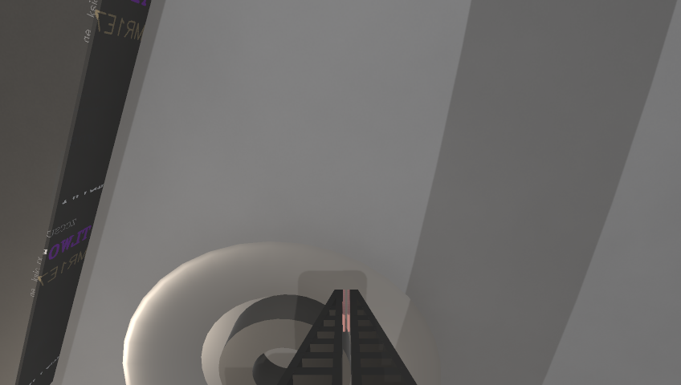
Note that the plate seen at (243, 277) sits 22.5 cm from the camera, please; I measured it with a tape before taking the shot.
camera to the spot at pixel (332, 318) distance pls 17.9 cm
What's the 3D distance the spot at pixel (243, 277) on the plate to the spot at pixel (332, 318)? 7.7 cm
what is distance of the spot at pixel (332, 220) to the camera 22.8 cm
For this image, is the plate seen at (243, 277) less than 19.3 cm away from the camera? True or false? false
